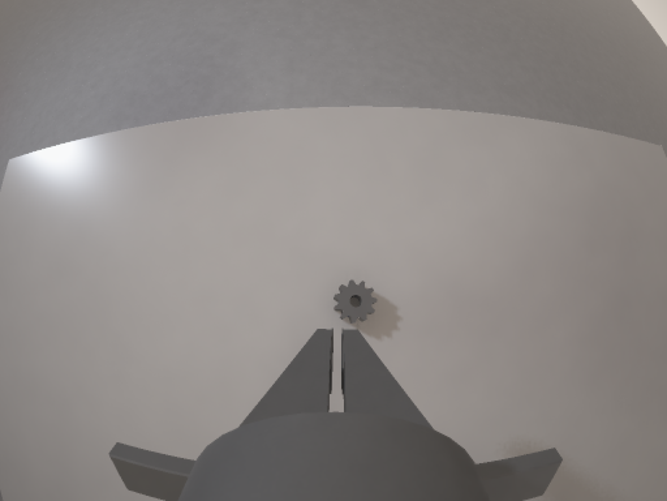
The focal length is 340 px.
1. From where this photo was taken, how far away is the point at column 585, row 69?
1.688 m
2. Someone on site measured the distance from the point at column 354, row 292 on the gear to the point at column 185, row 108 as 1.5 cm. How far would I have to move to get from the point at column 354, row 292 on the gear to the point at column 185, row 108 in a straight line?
I think there's been a mix-up: it looks like 1.469 m, not 1.5 cm.
